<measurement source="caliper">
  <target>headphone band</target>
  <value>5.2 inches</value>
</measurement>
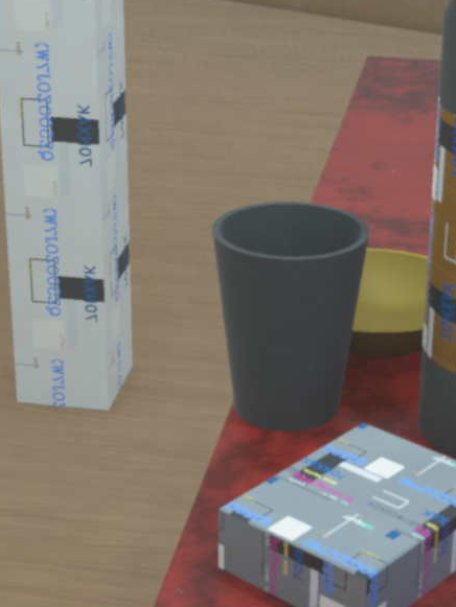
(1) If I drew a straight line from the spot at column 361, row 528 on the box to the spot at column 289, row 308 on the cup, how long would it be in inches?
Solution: 4.8
